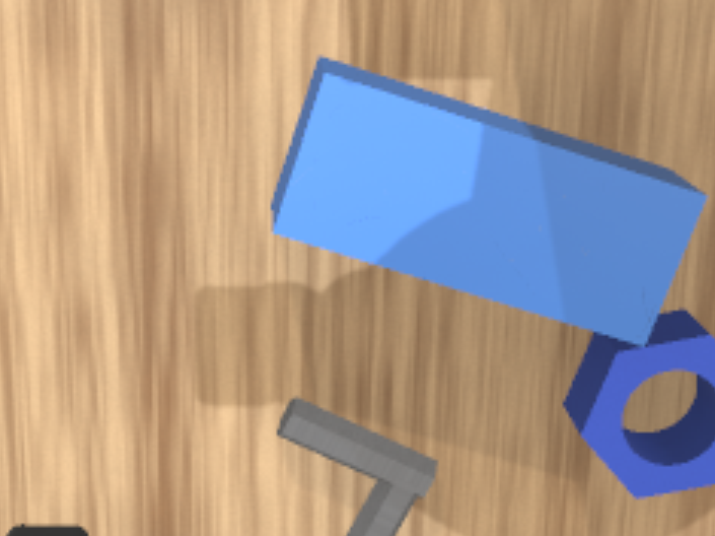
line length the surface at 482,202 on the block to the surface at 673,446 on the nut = 7 centimetres
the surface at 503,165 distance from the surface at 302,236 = 4 centimetres
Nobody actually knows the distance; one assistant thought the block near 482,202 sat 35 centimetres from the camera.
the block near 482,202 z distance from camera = 25 centimetres
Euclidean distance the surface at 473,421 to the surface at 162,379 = 7 centimetres
